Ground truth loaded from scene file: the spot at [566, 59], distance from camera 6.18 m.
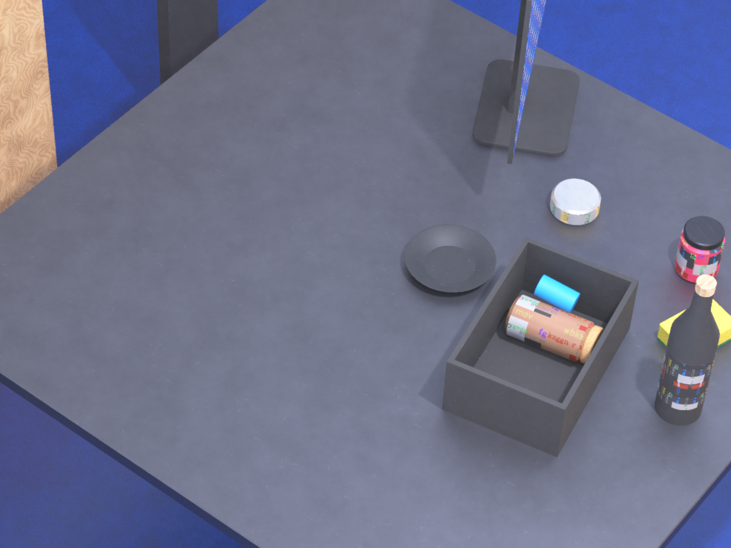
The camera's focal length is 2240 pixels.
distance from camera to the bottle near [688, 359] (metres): 4.09
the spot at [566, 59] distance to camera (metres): 6.18
